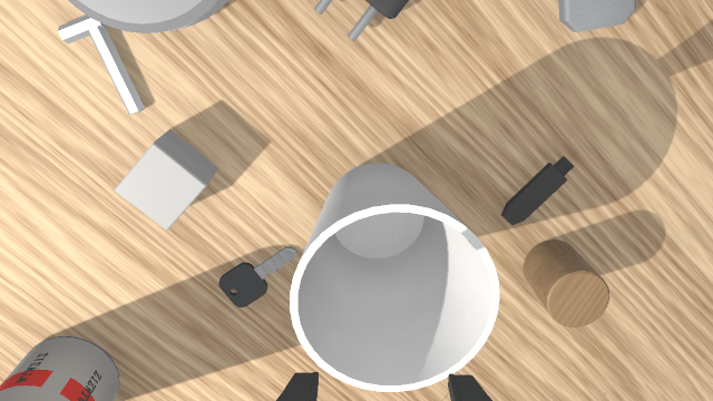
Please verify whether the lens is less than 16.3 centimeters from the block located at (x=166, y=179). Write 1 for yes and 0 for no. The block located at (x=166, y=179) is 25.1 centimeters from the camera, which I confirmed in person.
0

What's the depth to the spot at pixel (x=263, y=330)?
about 30.8 centimeters

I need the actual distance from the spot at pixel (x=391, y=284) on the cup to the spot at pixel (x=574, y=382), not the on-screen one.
about 13.1 centimeters

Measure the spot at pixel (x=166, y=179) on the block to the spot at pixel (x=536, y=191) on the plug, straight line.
about 16.8 centimeters

